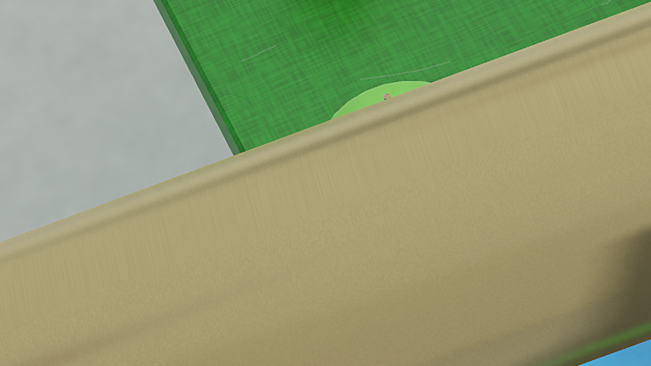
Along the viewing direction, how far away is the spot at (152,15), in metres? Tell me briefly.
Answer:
Relative to the camera, the spot at (152,15) sits at a depth of 2.58 metres.
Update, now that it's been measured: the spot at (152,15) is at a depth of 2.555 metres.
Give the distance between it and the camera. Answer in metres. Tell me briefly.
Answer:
In camera coordinates, the spot at (152,15) has a depth of 2.555 metres.
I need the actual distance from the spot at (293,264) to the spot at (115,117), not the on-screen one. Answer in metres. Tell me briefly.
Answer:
Straight-line distance, the spot at (293,264) to the spot at (115,117): 1.986 metres.
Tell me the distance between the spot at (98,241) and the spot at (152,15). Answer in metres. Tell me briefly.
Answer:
The 3D distance between the spot at (98,241) and the spot at (152,15) comes to 2.051 metres.
